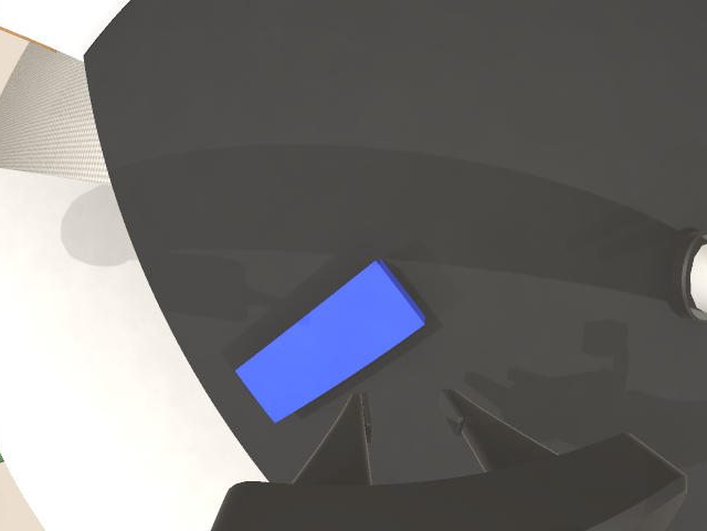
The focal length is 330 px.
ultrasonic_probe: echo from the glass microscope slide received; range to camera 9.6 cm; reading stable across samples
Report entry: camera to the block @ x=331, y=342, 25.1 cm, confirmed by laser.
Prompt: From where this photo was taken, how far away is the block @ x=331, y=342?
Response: 25.1 cm

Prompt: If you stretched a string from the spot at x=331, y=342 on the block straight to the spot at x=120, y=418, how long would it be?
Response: 53.9 cm

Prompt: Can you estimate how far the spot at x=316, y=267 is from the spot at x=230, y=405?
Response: 18.3 cm

